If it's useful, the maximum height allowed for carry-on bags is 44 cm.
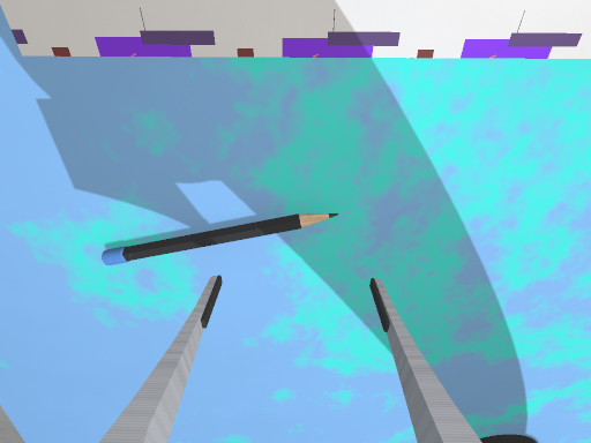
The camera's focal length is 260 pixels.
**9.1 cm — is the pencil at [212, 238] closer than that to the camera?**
No

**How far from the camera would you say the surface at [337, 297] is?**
15.7 cm

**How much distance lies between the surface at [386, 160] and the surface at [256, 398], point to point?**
20.6 cm

